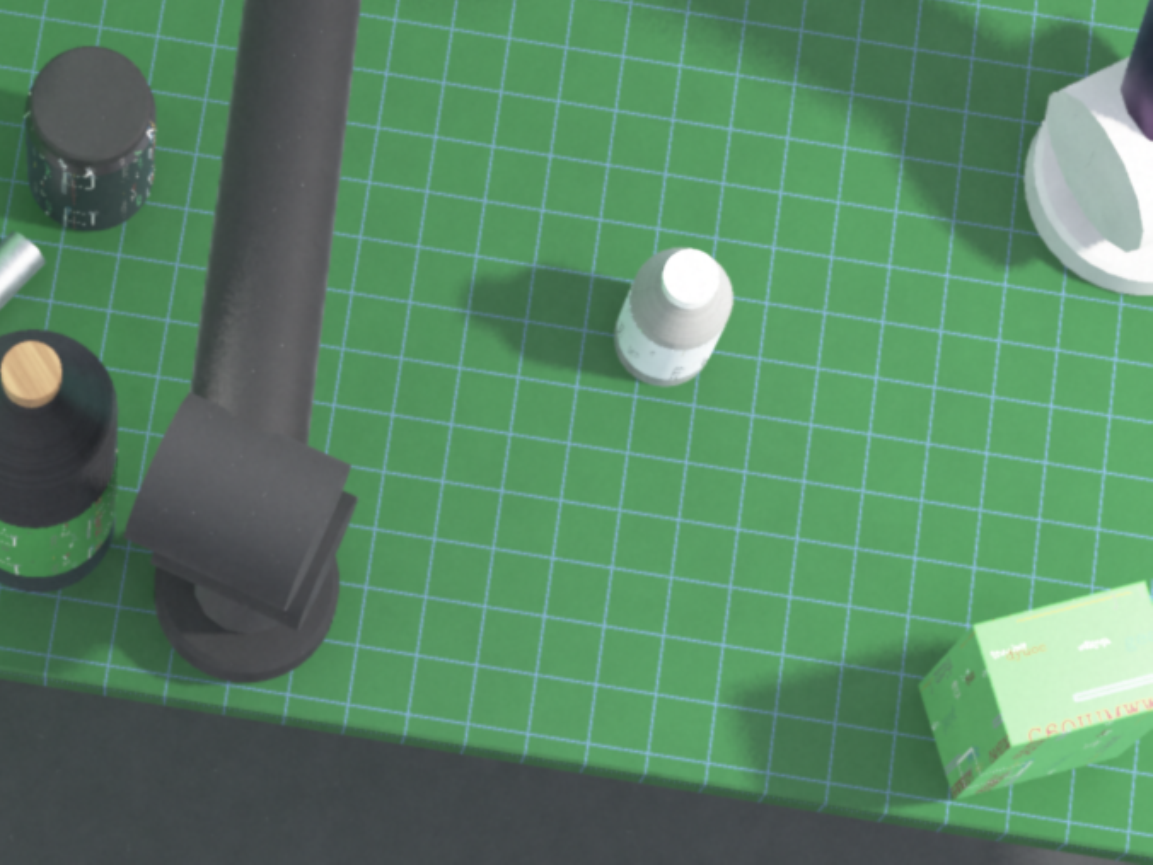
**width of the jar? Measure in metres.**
0.07

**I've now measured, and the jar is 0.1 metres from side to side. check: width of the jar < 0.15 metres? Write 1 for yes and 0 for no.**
1

